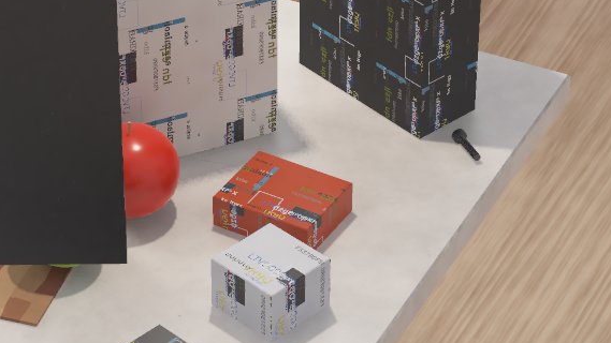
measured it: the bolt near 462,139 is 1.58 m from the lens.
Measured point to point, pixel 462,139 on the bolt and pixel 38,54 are 0.37 m apart.
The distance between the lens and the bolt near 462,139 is 1.58 m.
